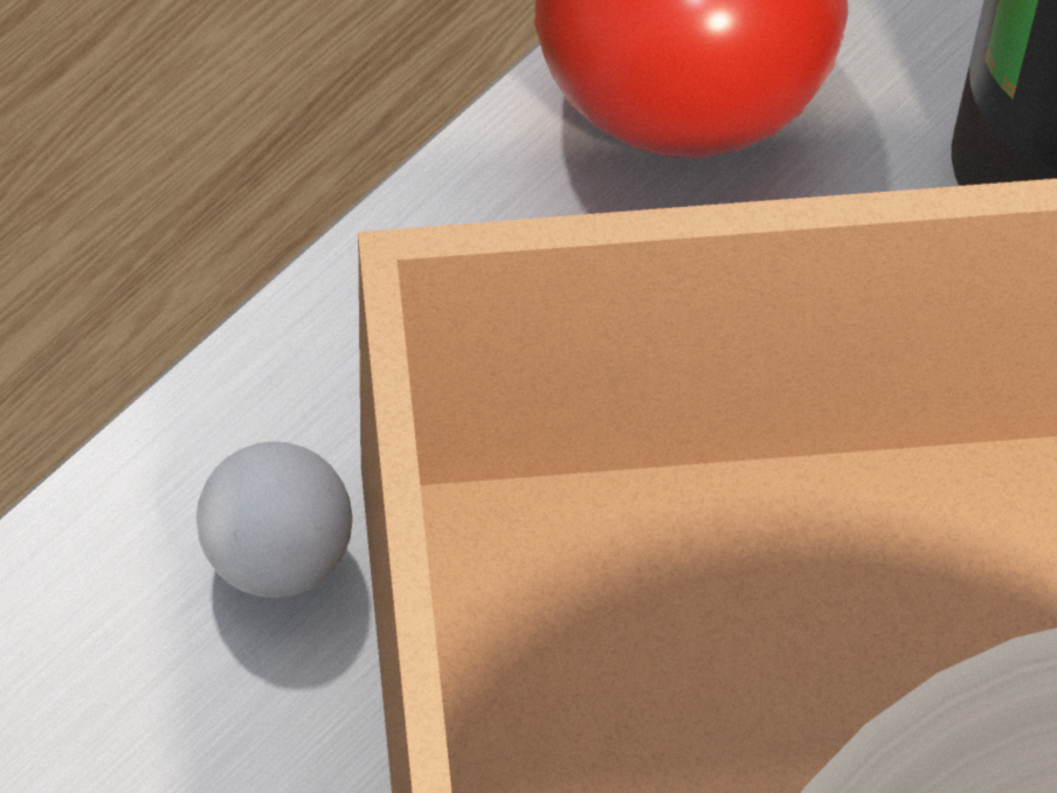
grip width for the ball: 39mm.
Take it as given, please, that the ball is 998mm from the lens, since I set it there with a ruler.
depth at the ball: 998mm.
